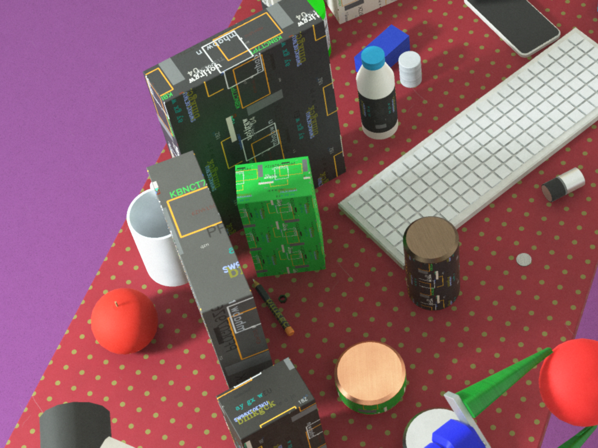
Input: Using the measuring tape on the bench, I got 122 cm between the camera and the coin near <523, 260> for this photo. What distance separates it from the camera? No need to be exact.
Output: From what you told me, 122 cm.
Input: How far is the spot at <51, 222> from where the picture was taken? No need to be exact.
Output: 213 cm from the camera.
